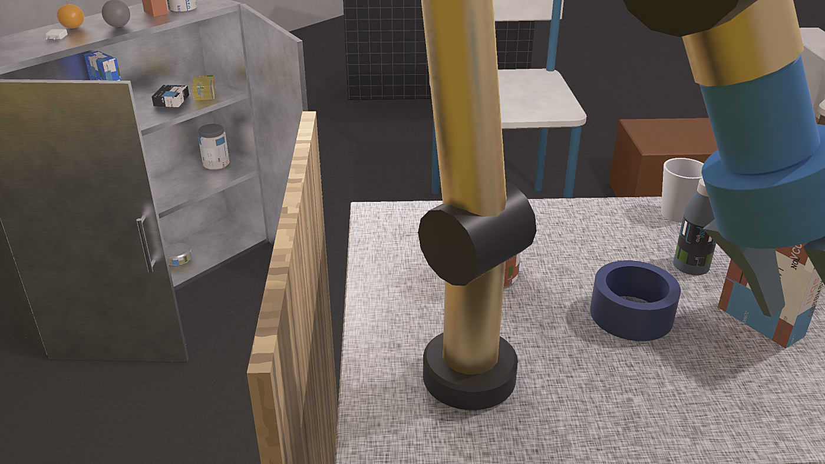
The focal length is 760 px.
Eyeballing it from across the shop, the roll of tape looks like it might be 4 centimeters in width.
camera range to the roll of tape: 89.1 centimeters
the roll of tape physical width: 9.8 centimeters
